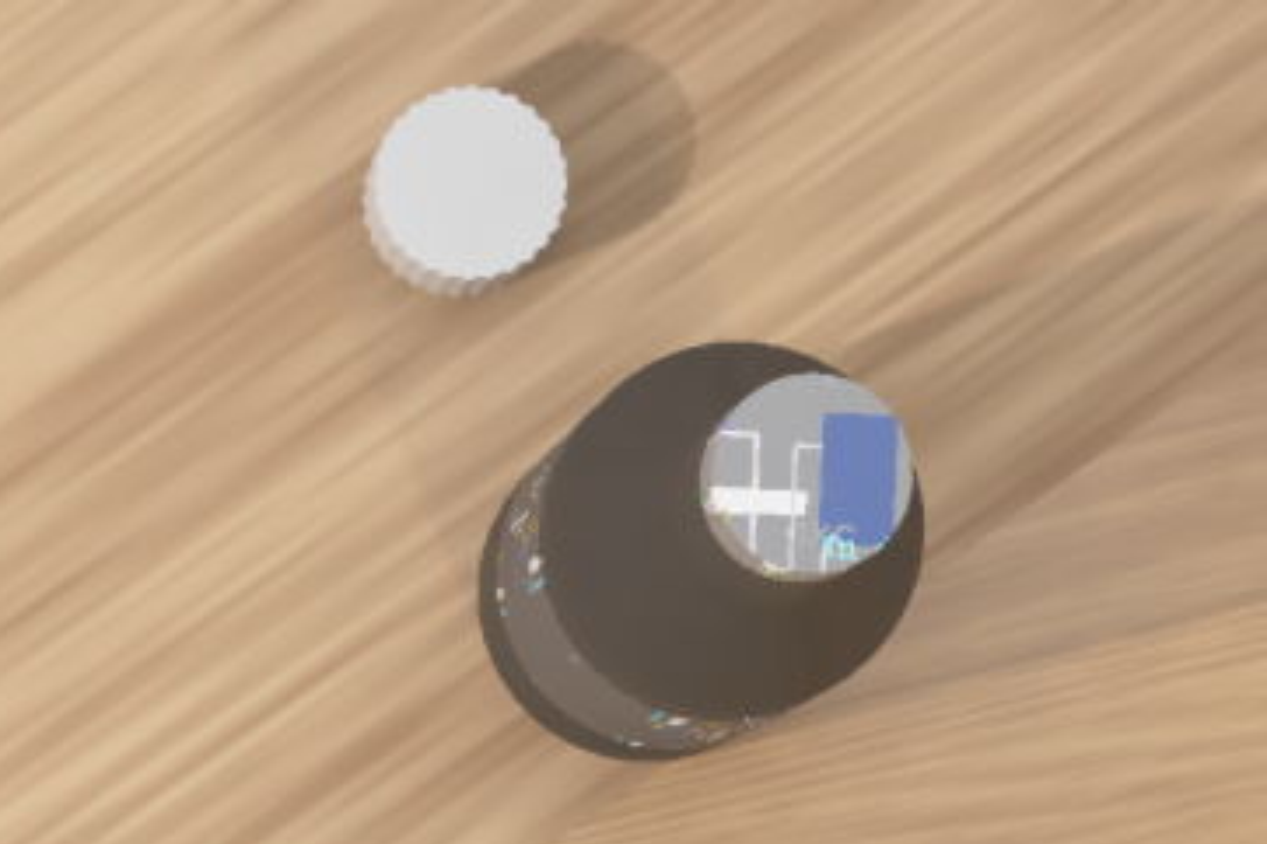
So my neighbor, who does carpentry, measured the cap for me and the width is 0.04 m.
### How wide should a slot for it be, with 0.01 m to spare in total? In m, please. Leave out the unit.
0.05

